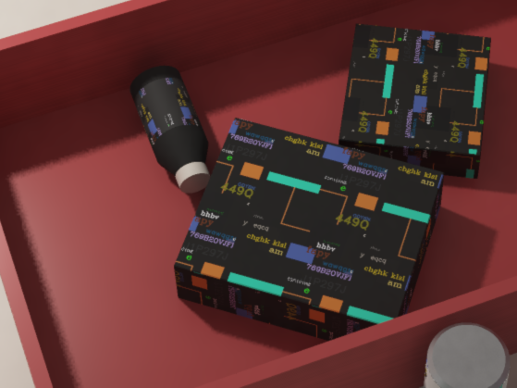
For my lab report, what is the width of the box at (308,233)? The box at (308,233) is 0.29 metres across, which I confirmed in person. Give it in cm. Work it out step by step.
Physical span = 29.0 cm (given)
So the width is 29.0 cm.
